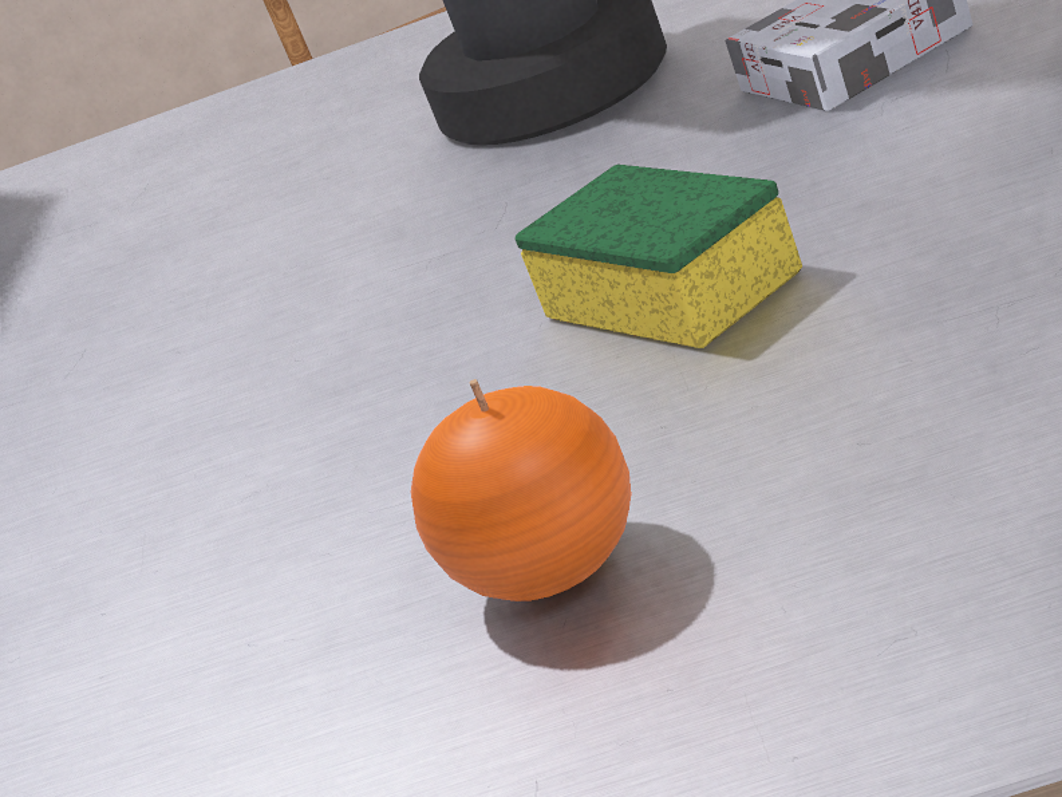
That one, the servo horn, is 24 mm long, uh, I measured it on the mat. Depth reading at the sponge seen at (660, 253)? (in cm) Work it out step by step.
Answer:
Actual size ≈ 11.0 cm
Edge pixels: (515, 241), (798, 270)
Apparent size = sqrt((798 - 515)^2 + (270 - 241)^2) = 284 px
Focal length ≈ 1950 px
Depth = focal length * actual size / apparent size = 1950 * 11.0 / 284 = 75.5 cm
